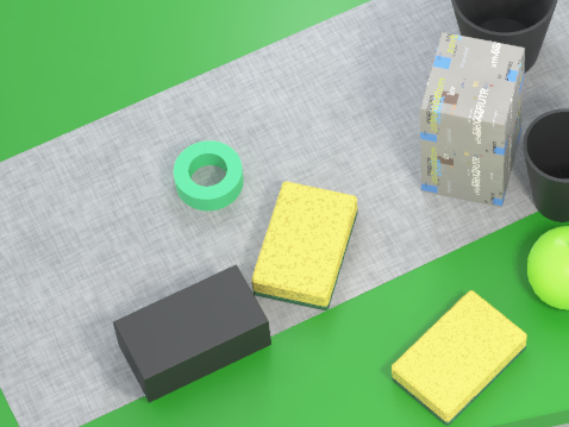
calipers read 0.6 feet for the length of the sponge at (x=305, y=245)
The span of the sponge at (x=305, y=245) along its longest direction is 0.6 feet.
